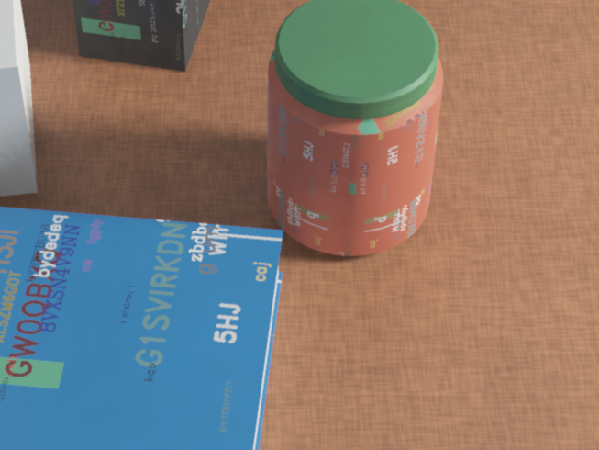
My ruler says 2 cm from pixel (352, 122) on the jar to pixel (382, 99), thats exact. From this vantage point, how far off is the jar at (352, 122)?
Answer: 79 cm
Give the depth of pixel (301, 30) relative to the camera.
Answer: 80.9 cm
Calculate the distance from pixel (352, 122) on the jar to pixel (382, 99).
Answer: 2 cm
